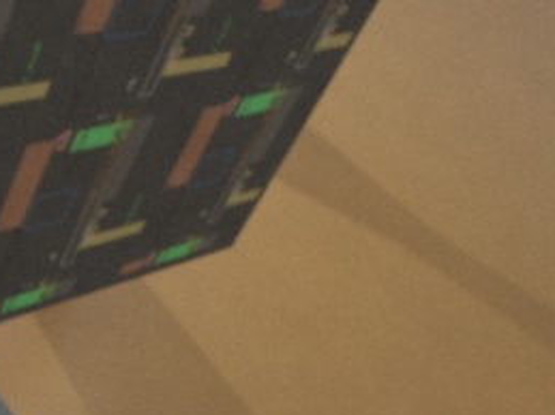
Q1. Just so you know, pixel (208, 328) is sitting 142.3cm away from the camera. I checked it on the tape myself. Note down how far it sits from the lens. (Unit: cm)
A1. 142.3cm.

